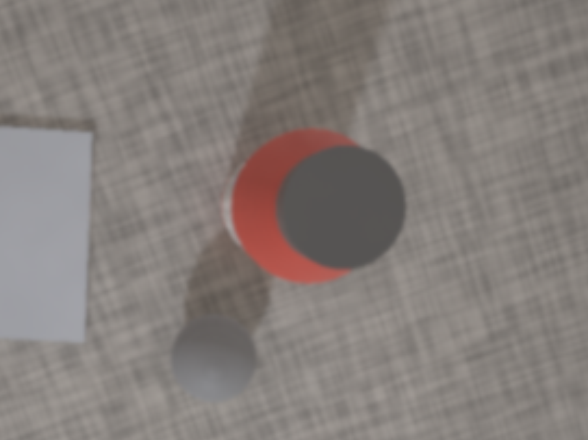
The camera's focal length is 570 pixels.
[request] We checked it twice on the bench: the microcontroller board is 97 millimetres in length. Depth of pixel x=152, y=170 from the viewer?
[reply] Roughly 266 millimetres from the viewpoint.
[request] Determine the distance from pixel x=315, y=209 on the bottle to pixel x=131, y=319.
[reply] They're about 161 millimetres apart.
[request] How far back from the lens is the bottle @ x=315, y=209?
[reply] Somewhere near 139 millimetres.
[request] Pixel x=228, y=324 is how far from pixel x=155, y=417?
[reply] Around 69 millimetres.
